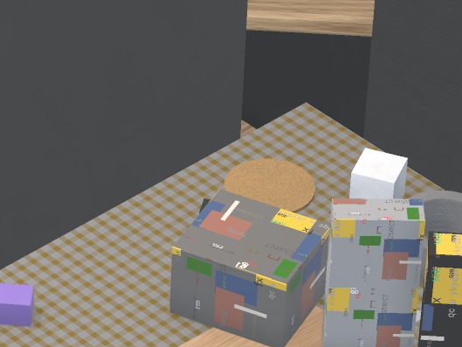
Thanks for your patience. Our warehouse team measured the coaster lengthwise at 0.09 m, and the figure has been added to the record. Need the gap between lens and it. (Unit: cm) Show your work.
Physical size ≈ 9.0 cm, as given
Opposite edges: (233, 168), (313, 194)
Size in pixels = sqrt((313 - 233)^2 + (194 - 168)^2) = 84 px
Focal length ≈ 3650 px
Depth = focal length * physical size / size in pixels = 3650 * 9.0 / 84 = 391.1 cm
